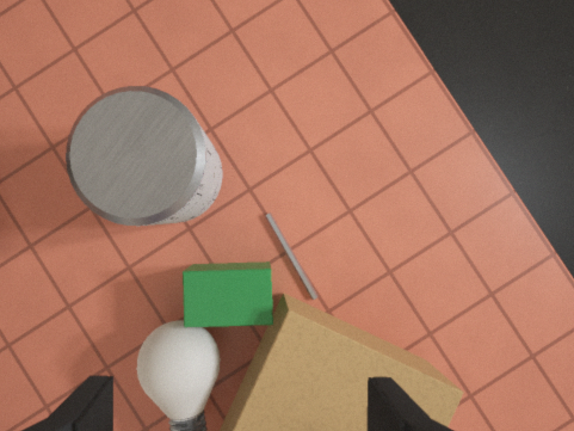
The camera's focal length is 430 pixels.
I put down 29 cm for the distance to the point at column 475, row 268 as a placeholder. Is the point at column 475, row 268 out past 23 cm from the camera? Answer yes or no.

Yes.

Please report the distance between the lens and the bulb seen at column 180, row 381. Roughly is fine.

~27 cm.

